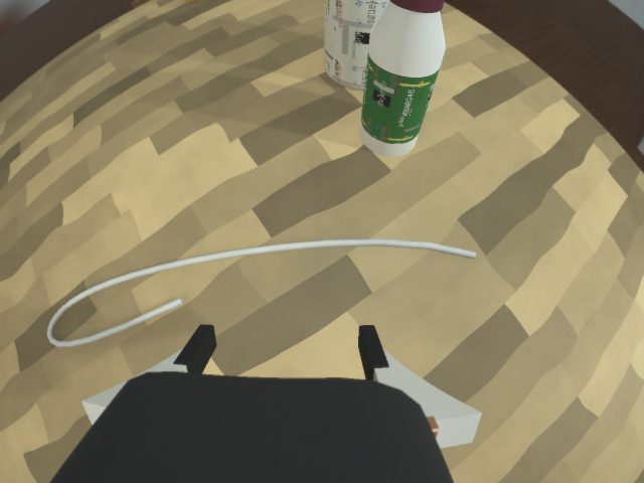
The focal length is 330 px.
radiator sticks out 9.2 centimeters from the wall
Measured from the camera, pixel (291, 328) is 19 centimeters away.
